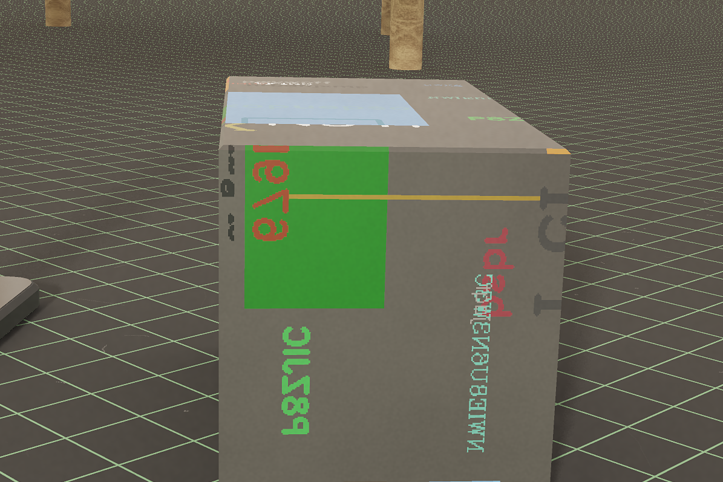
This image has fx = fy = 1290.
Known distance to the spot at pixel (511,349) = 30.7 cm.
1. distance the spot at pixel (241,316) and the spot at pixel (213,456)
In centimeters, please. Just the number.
7.1
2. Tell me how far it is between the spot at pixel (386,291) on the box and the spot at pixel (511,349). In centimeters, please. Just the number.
3.3
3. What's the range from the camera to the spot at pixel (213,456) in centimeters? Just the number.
35.6
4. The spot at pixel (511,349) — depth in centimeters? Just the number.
30.7
